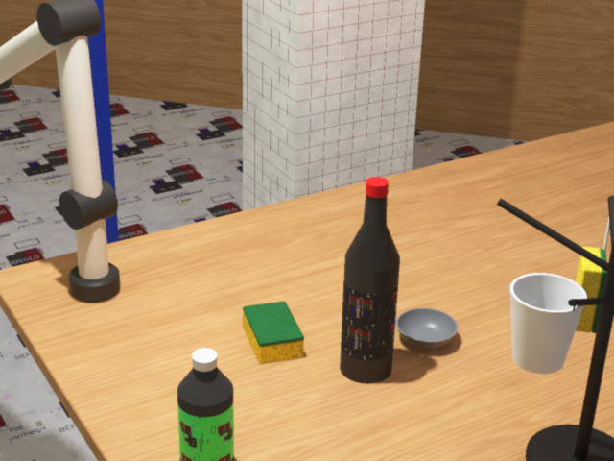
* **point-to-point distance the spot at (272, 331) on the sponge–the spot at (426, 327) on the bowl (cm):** 25
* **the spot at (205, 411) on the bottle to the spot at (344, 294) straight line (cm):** 29
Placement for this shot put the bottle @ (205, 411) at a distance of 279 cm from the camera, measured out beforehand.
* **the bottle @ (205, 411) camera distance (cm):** 279
